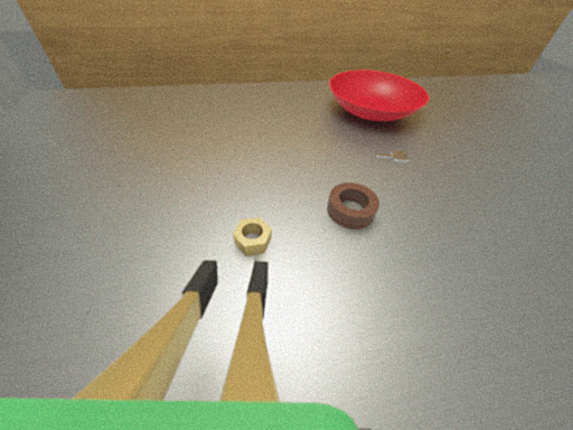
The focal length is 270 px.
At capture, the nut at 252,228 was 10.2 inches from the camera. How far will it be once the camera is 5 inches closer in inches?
It works out to 5.2 inches.
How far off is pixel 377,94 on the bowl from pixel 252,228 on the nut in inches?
Straight line: 15 inches.
